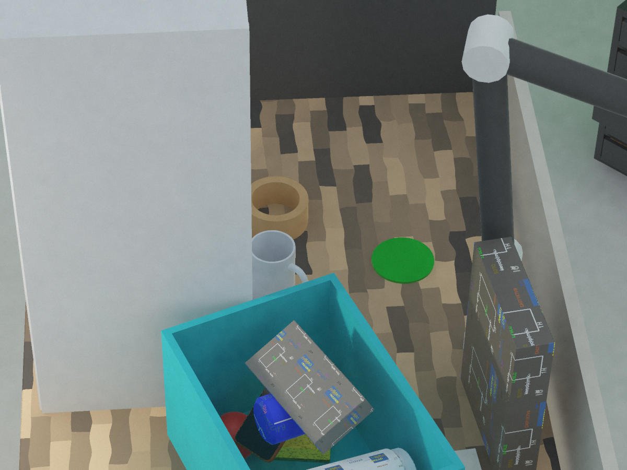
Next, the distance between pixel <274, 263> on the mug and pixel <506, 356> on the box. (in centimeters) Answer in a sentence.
Measured point to point, pixel <274, 263> on the mug and pixel <506, 356> on the box are 45cm apart.
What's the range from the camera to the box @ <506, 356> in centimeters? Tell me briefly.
The camera sees the box @ <506, 356> at a depth of 261cm.
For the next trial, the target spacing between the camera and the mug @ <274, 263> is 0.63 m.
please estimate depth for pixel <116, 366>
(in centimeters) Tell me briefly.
The distance between the lens and pixel <116, 366> is 278cm.
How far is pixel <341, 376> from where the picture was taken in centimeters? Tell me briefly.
In camera coordinates, pixel <341, 376> has a depth of 260cm.
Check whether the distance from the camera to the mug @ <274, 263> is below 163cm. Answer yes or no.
No.
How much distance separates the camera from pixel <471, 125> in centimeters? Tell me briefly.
Pixel <471, 125> has a depth from the camera of 330cm.
